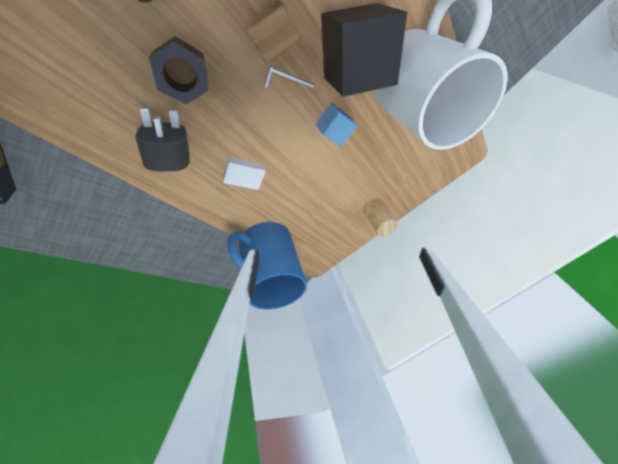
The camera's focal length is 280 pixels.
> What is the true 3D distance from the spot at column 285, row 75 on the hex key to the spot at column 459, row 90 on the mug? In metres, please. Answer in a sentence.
The vector from the spot at column 285, row 75 on the hex key to the spot at column 459, row 90 on the mug has a length of 0.165 m.
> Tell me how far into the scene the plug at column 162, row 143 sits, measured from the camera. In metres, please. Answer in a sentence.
The distance between the lens and the plug at column 162, row 143 is 0.225 m.
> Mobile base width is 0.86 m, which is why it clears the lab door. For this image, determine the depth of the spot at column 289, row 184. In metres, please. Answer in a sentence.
The range from the camera to the spot at column 289, row 184 is 0.34 m.
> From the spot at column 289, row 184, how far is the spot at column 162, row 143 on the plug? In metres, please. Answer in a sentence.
Measured point to point, the spot at column 162, row 143 on the plug and the spot at column 289, row 184 are 0.151 m apart.
